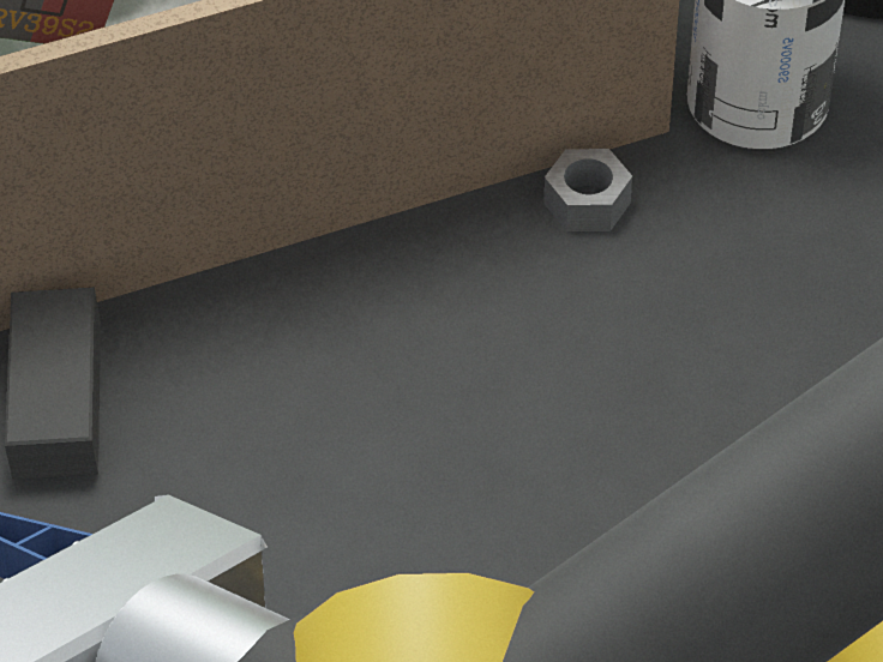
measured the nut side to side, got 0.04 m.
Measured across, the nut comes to 0.04 m.
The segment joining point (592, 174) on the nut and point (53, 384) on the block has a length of 0.28 m.
